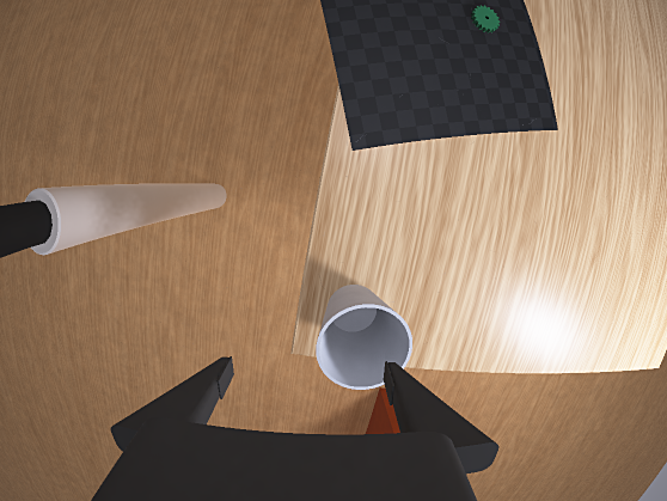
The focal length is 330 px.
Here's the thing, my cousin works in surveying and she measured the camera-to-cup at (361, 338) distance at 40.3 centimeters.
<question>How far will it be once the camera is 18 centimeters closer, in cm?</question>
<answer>22.3 centimeters.</answer>
